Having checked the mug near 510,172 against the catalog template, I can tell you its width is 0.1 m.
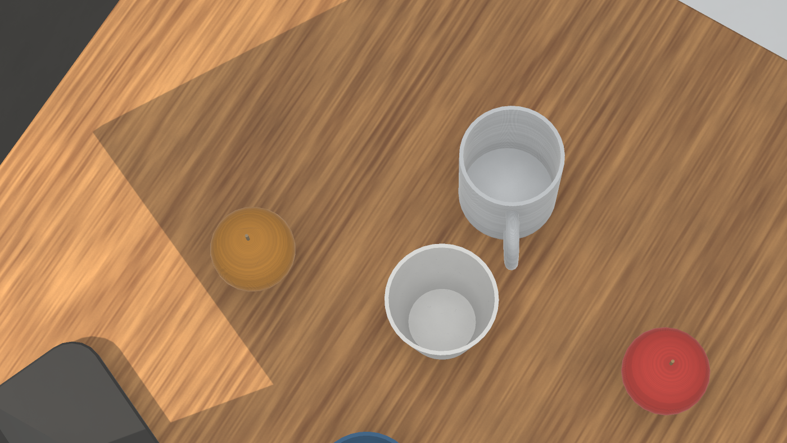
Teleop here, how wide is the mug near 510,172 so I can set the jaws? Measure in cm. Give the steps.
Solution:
True size = 10.0 cm, as given
Answer: 10.0 cm
